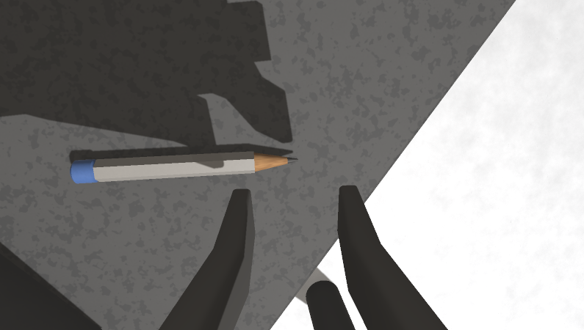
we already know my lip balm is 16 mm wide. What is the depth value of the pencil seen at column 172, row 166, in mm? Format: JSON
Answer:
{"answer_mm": 143}
